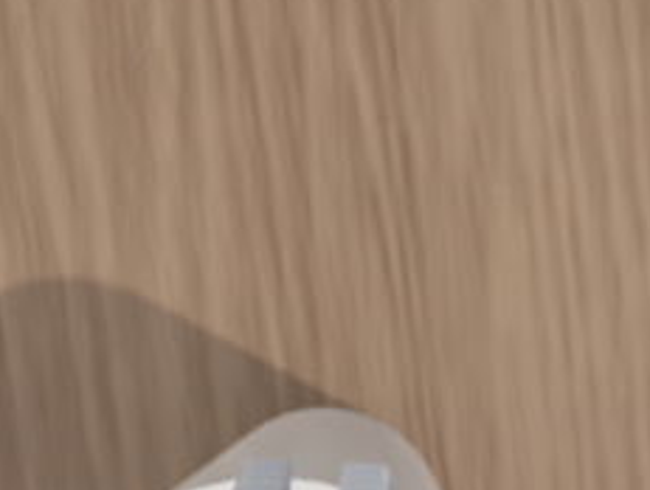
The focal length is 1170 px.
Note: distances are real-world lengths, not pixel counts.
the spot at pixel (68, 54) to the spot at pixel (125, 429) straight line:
10 centimeters
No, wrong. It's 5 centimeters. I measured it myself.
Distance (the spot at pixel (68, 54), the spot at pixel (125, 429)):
5 centimeters
